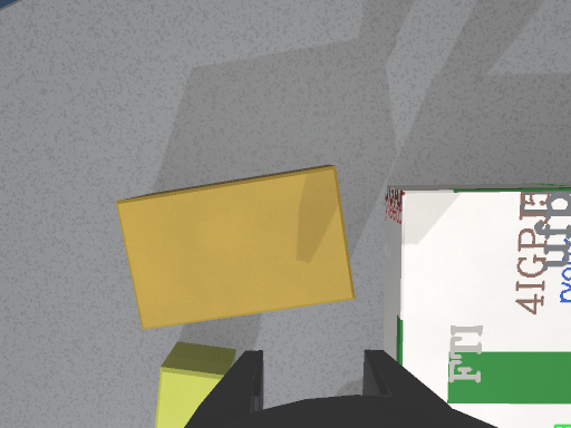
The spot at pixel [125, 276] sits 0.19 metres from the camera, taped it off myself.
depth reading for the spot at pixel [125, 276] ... 0.19 metres
